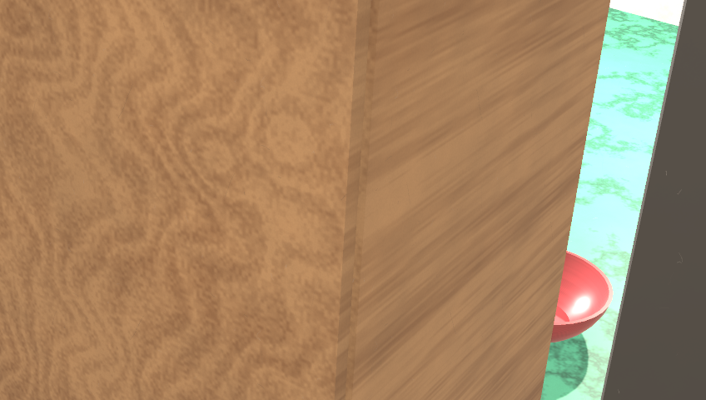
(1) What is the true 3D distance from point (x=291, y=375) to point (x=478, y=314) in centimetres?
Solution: 13.4 cm
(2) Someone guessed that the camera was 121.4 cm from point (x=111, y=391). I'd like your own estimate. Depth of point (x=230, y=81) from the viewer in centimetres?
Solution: 41.5 cm
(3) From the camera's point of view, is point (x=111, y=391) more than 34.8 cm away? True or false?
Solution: true
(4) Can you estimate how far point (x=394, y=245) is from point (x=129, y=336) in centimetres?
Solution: 15.4 cm
